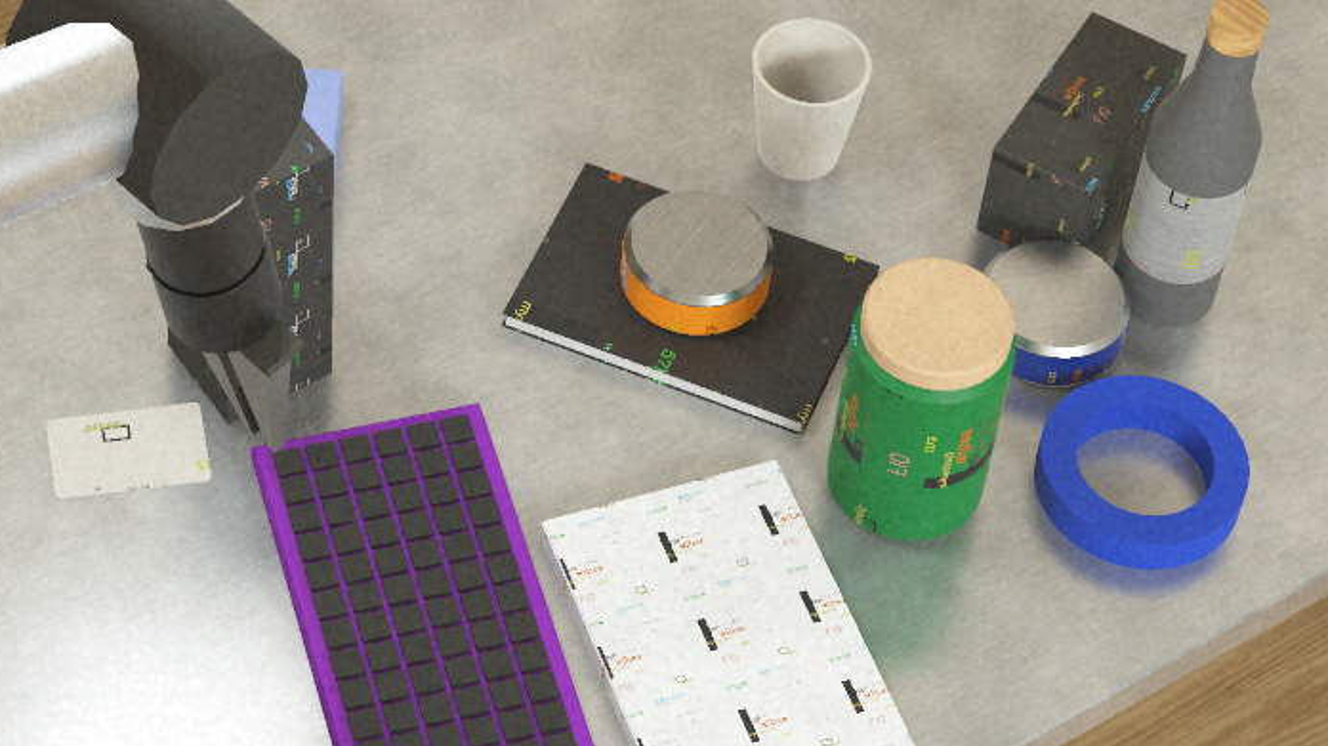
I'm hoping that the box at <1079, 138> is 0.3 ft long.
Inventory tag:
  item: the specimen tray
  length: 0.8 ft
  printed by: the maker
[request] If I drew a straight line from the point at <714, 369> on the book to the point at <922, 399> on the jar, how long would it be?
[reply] ~0.6 ft.
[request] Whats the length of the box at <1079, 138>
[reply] ~0.5 ft.
